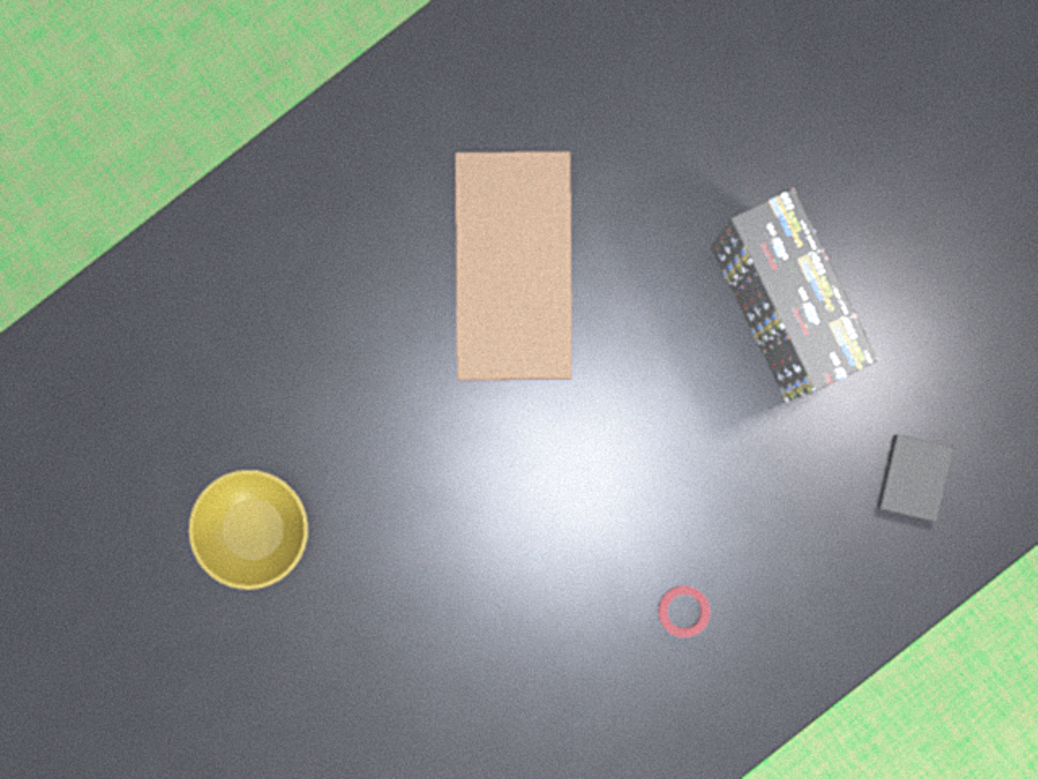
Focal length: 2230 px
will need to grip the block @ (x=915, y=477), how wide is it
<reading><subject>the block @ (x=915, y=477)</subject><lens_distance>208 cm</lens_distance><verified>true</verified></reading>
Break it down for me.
Depth: about 208.0 cm, as given
Edge pixels: (884, 470), (944, 484)
Size in the image = sqrt((944 - 884)^2 + (484 - 470)^2) = 62 px
Actual size = depth * size in the image / focal length = 208.0 * 62 / 2230 = 5.8 cm
